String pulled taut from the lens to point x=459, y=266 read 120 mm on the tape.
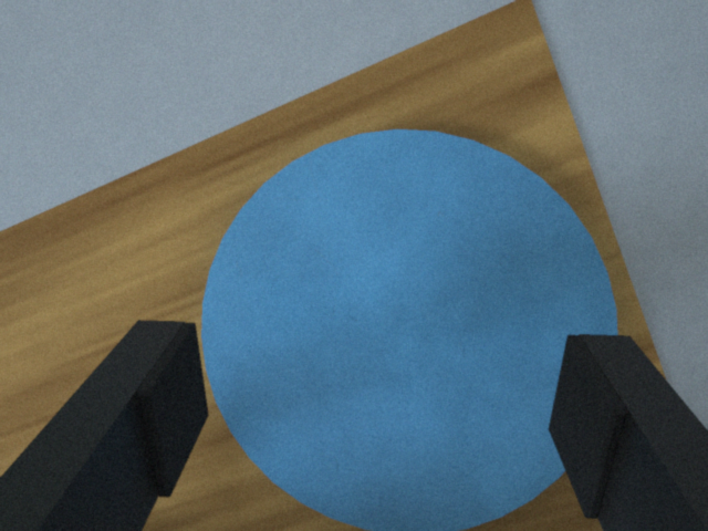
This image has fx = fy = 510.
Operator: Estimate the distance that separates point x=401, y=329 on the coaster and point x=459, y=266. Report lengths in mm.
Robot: 21
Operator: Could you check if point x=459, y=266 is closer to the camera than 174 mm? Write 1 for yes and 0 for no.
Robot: 1
